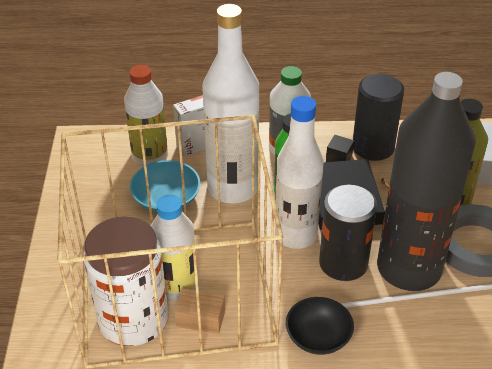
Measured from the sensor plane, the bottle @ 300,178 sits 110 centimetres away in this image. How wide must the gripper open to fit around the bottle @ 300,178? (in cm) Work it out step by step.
Distance from the camera ~ 110.0 cm (given)
Endpoints: (277, 171), (322, 173)
Apparent size = sqrt((322 - 277)**2 + (173 - 171)**2) = 45 px
Focal length ~ 820 px
Physical size = distance from the camera * apparent size / focal length = 110.0 * 45 / 820 = 6.0 cm
